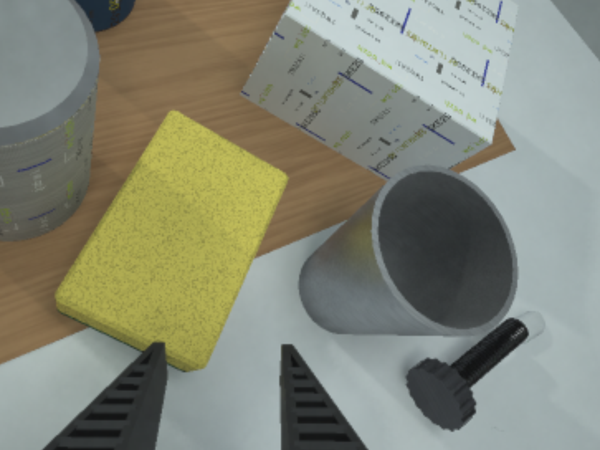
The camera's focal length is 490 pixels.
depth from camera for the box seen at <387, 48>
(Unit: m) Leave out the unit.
0.268

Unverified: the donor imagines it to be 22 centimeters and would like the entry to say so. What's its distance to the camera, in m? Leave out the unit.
0.268

